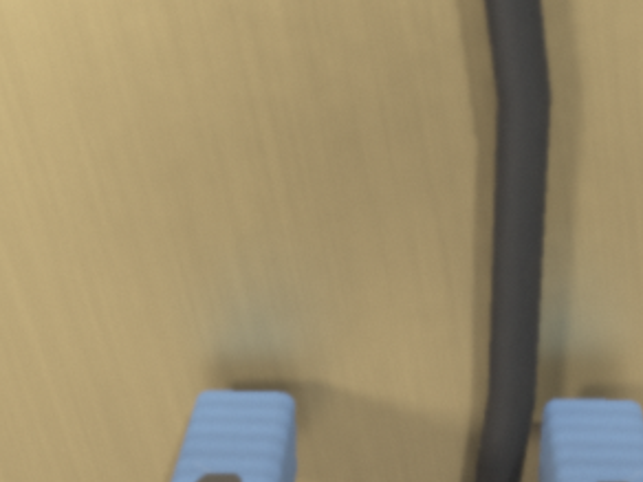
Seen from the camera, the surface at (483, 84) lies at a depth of 10.9 centimeters.
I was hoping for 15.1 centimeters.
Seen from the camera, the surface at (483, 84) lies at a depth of 10.9 centimeters.
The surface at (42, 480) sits 13.3 centimeters from the camera.
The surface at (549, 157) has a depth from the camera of 11.2 centimeters.
